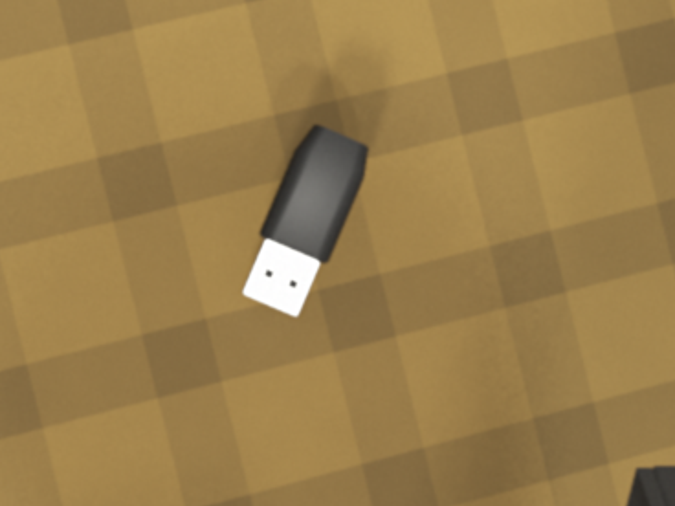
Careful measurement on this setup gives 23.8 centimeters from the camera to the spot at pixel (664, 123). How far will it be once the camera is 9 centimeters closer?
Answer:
It works out to 14.8 centimeters.
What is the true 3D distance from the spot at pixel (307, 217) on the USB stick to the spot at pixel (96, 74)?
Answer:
5.3 centimeters
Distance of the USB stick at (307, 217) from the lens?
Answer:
That's 21.9 centimeters.
